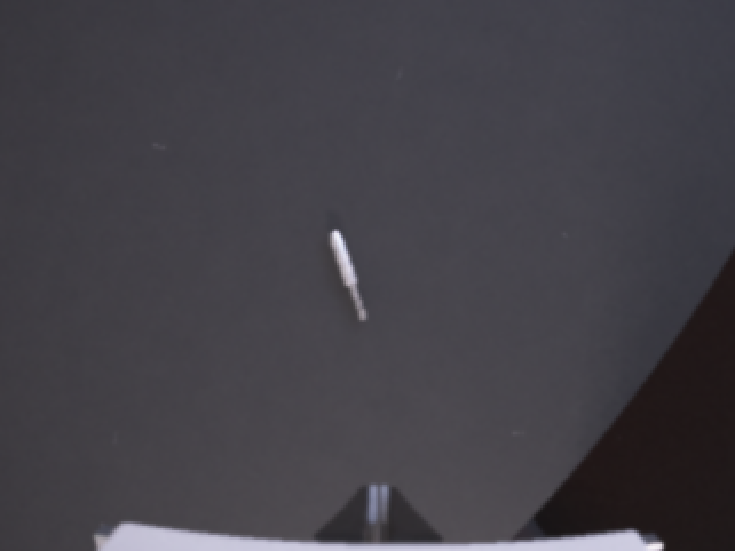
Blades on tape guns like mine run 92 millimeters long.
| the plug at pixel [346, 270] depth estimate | 393 millimeters |
